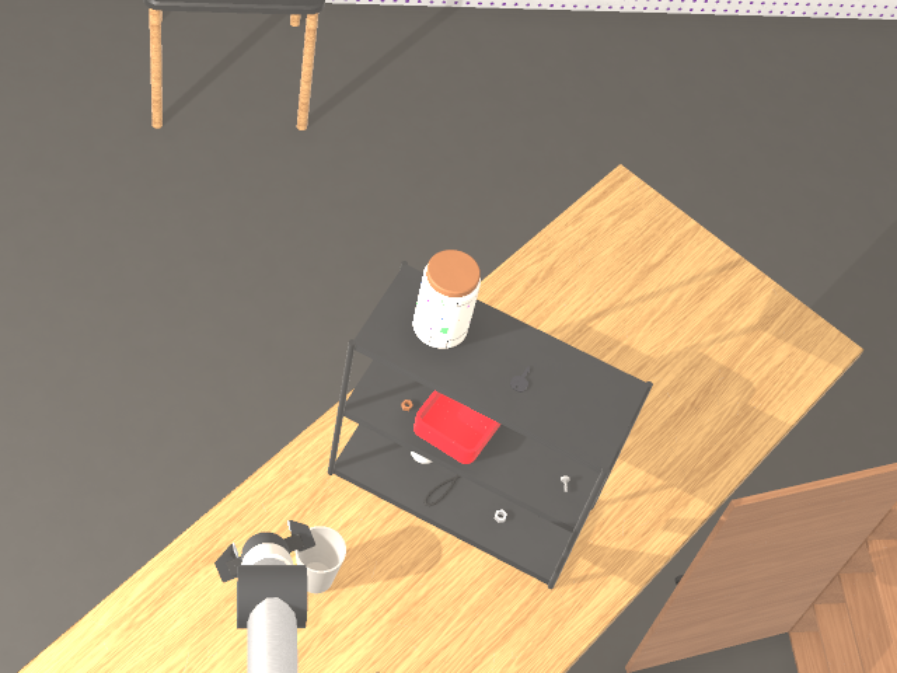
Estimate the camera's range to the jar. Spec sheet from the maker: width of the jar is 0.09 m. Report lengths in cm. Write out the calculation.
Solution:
Actual span = 9.0 cm (given)
Endpoints: (419, 292), (473, 305)
Span in the image = sqrt((473 - 419)**2 + (305 - 292)**2) = 56 px
Focal length ~ 1540 px
Depth = focal length * actual span / span in the image = 1540 * 9.0 / 56 = 247.5 cm
